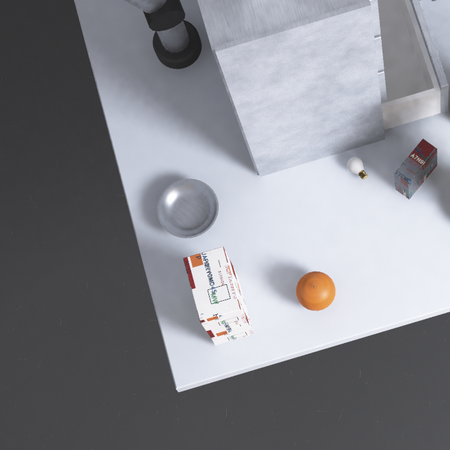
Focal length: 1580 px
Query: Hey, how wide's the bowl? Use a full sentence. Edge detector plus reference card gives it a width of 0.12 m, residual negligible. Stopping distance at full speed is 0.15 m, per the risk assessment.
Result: Measured across, the bowl comes to 0.12 m.
